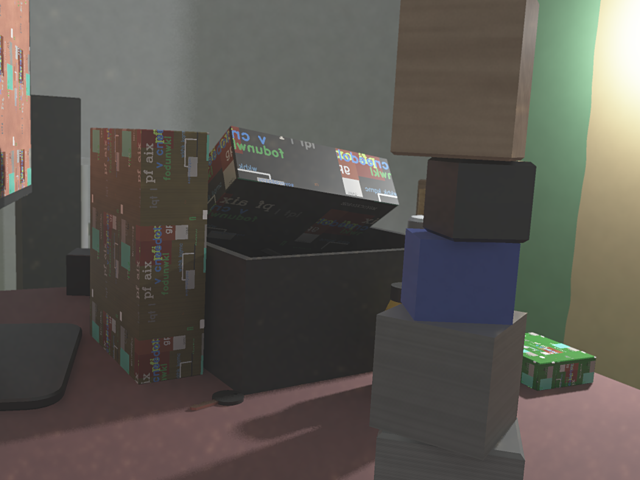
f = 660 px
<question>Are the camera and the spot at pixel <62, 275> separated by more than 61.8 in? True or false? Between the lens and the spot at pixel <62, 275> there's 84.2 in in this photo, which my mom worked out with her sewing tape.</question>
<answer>True</answer>
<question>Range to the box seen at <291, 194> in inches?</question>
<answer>The camera is 27.1 in from the box seen at <291, 194>.</answer>
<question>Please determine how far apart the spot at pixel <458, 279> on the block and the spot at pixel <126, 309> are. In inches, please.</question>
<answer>Straight line: 17.4 in.</answer>
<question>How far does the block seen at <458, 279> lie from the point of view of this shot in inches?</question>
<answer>The depth is 8.8 in.</answer>
